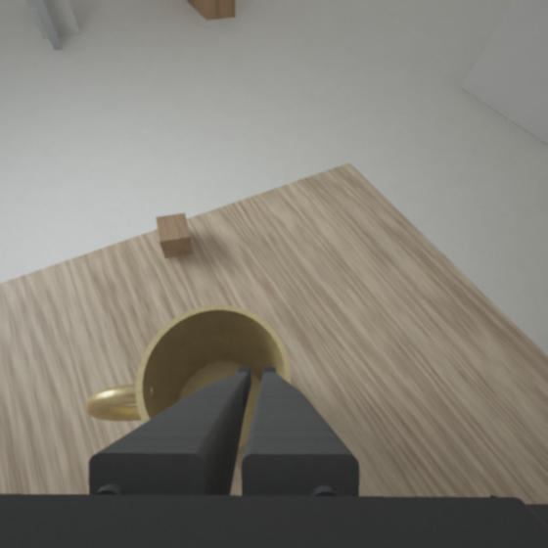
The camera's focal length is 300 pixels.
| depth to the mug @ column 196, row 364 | 232 mm |
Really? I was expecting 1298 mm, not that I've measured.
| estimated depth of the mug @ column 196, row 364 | 232 mm |
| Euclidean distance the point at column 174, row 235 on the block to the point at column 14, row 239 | 1051 mm |
